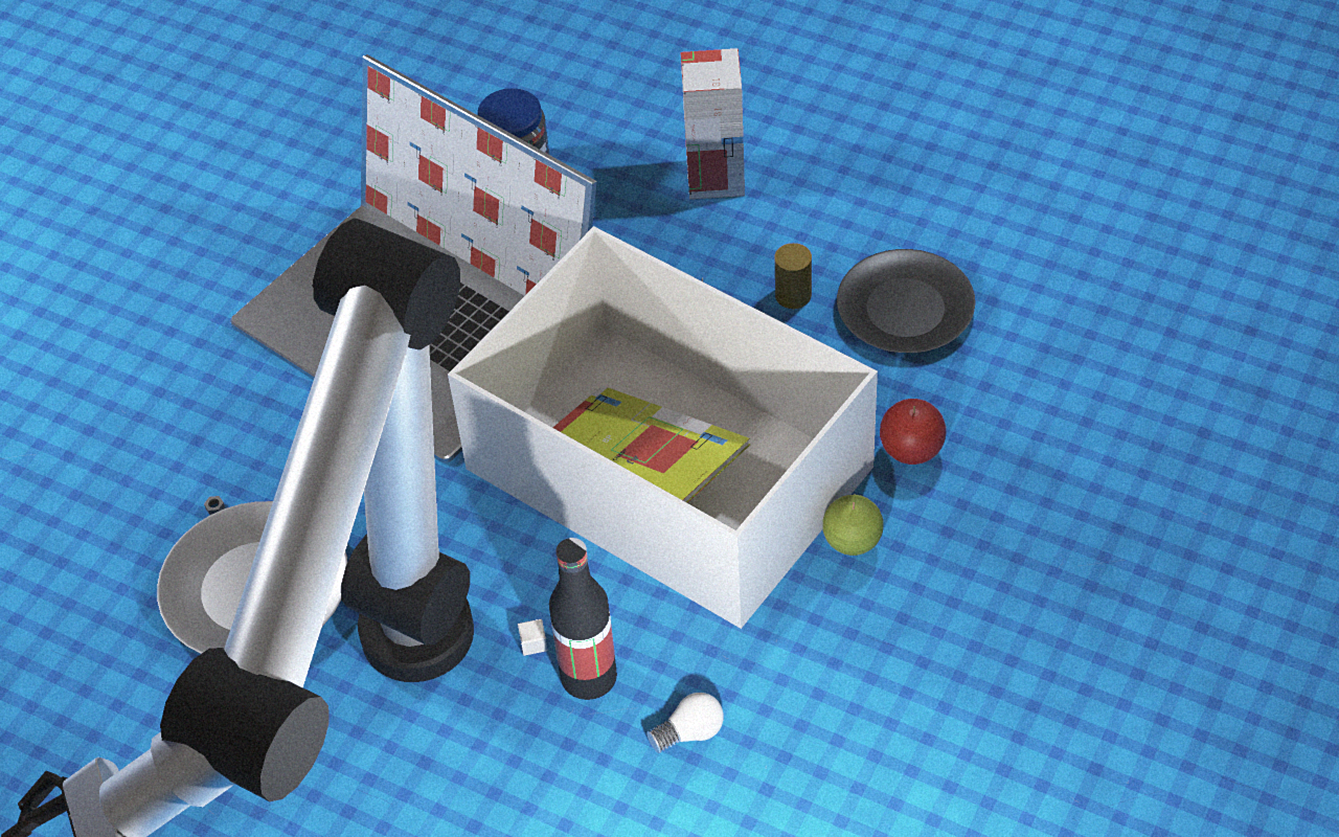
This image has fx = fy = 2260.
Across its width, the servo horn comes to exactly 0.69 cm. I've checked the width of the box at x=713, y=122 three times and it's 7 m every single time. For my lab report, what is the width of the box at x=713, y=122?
About 7 cm, going by the photo. Is 7 m a typo?
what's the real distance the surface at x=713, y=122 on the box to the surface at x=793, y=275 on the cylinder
22 cm
